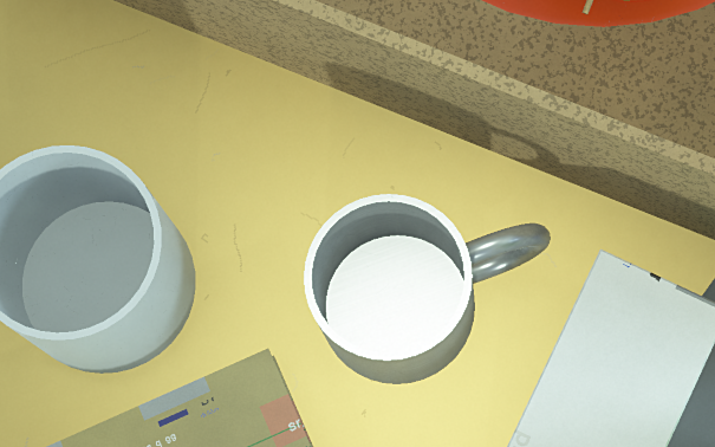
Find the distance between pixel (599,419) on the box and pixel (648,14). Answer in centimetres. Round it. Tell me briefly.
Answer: Somewhere around 17 centimetres.
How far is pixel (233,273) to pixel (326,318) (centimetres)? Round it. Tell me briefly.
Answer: Roughly 5 centimetres.
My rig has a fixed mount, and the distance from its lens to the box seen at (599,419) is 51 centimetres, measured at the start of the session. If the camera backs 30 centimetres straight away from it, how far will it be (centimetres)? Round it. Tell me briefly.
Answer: Going by the figure you gave, it's 81 centimetres.
